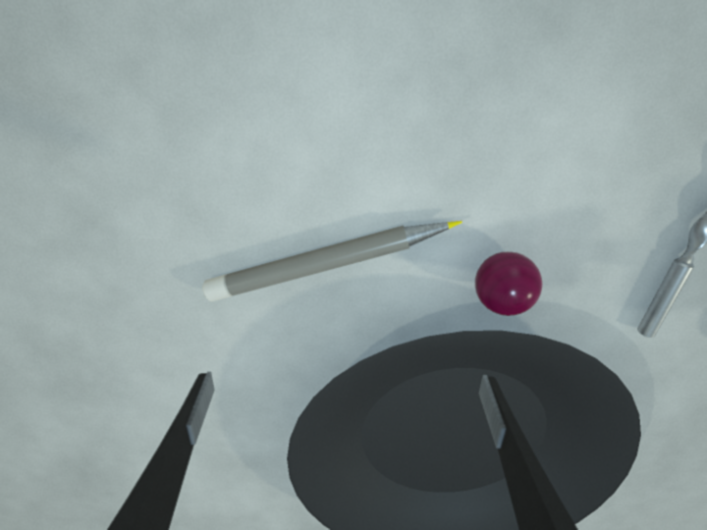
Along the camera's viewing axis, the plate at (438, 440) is 25.8 cm out.
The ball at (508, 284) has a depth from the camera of 18 cm.
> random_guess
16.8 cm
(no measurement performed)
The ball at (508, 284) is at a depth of 18 cm.
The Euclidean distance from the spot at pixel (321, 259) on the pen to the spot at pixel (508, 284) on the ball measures 7.7 cm.
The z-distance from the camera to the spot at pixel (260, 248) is 20 cm.
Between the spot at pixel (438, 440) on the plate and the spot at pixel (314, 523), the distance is 11.7 cm.
